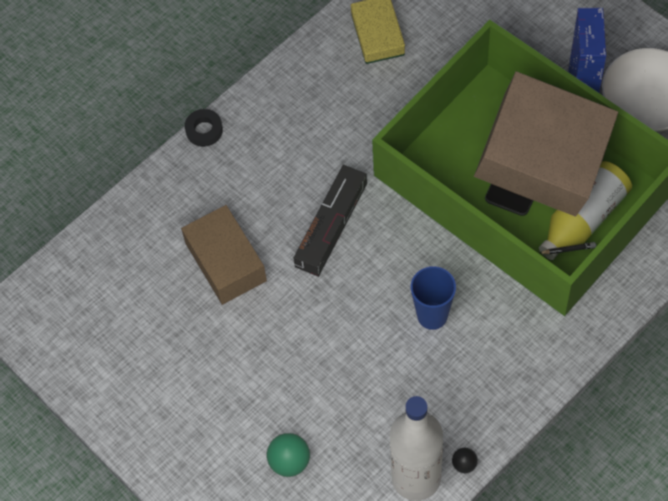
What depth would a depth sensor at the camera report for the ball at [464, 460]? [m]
I'd say 2.45 m.
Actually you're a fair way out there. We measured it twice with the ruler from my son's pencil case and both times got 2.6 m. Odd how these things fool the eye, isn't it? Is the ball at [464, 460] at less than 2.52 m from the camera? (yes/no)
No
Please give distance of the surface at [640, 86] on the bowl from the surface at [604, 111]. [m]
It comes to 0.24 m.
